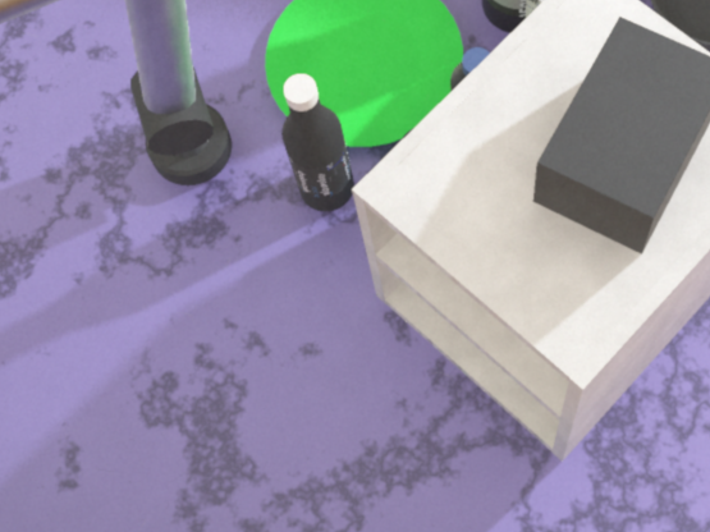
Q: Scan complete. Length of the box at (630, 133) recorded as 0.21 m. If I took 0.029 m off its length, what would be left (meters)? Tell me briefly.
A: That comes to 0.181 m.
